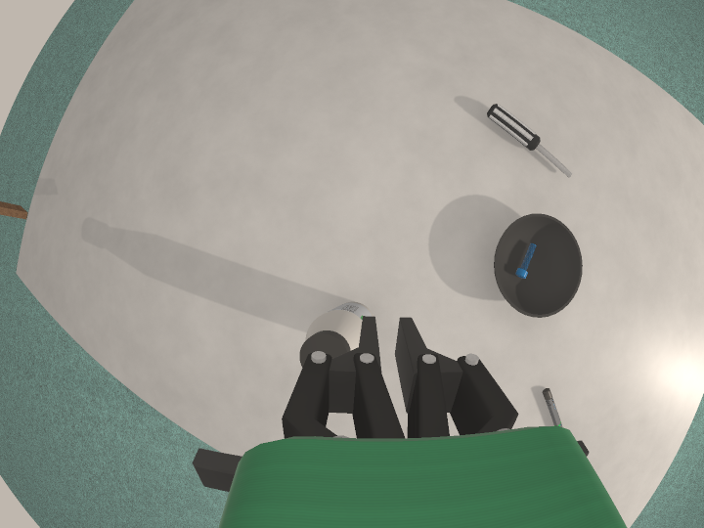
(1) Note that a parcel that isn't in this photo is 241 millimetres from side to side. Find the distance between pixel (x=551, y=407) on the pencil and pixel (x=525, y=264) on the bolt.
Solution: around 172 millimetres
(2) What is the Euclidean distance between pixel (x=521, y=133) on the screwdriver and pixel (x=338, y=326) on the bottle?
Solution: around 290 millimetres
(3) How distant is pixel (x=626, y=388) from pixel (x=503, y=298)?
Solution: around 236 millimetres
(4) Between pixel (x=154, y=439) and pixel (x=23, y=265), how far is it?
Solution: around 1336 millimetres
